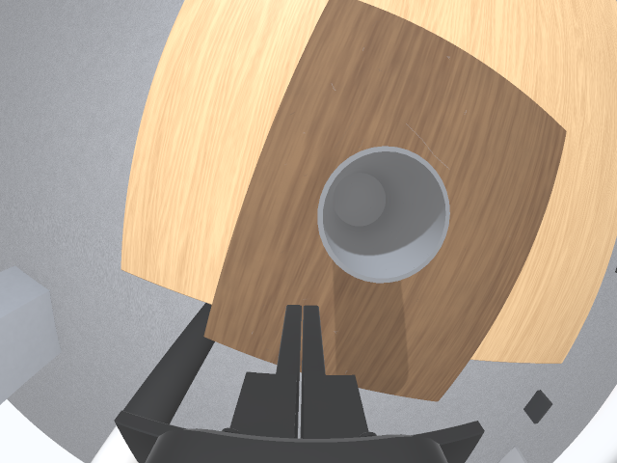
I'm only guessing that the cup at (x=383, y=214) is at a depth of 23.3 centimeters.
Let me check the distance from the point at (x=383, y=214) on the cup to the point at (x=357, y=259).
8.8 centimeters
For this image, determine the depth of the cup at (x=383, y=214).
25.2 centimeters
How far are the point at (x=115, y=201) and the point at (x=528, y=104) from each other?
158.2 centimeters
